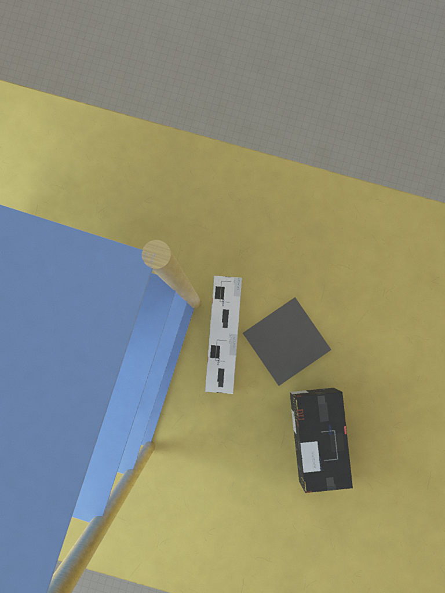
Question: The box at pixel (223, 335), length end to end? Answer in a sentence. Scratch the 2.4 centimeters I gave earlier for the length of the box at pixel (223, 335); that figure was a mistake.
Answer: The longest visible dimension of the box at pixel (223, 335) is 18.1 centimeters.

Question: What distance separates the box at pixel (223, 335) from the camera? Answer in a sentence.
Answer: Seen from the camera, the box at pixel (223, 335) lies at a depth of 110.4 centimeters.

